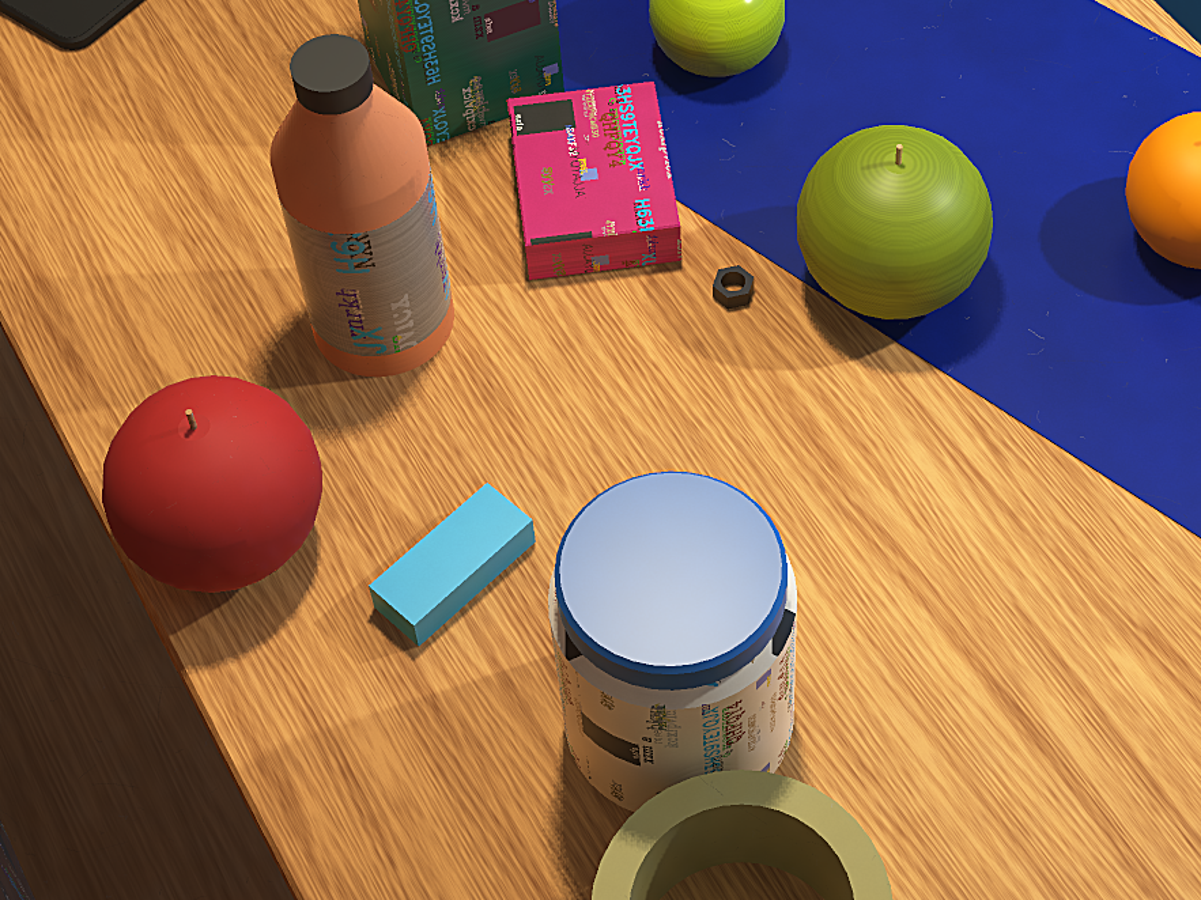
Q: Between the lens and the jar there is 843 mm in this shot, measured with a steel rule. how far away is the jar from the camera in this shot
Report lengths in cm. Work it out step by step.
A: Depth ≈ 84.3 cm (given)
Answer: 84.3 cm
